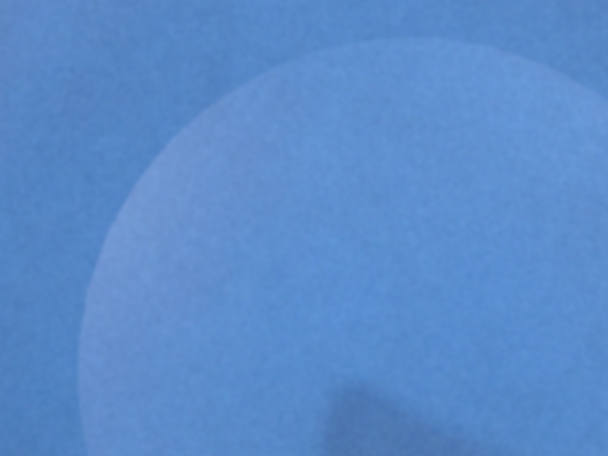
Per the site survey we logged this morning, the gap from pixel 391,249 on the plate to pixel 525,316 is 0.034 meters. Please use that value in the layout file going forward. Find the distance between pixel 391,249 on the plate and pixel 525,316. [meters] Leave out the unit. 0.034
